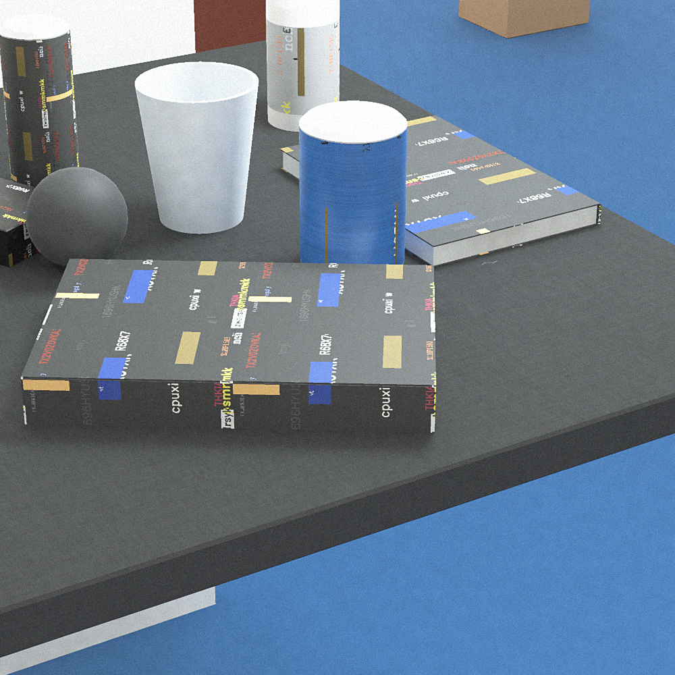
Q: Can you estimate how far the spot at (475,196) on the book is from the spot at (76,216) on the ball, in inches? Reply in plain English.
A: About 12 inches.
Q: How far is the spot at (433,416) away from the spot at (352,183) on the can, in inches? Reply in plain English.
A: My estimate is 8.5 inches.
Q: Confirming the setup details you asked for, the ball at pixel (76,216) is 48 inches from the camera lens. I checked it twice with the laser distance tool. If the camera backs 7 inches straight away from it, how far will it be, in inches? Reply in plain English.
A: Going by the figure you gave, it's 55 inches.
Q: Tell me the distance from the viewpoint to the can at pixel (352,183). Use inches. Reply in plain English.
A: 47.4 inches.
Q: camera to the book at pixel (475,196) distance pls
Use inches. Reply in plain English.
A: 52.5 inches.
